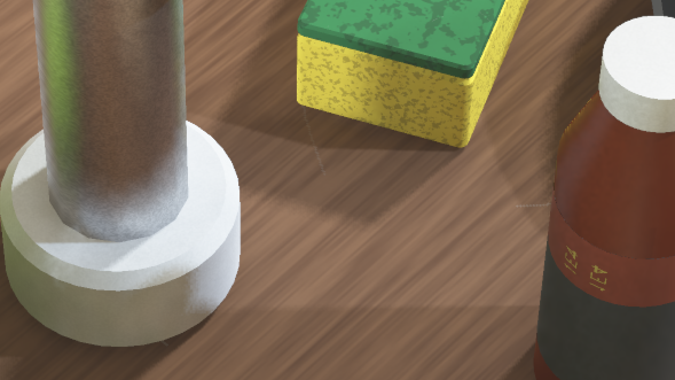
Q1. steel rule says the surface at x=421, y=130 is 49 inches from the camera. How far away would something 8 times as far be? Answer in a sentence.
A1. It works out to 392 inches.

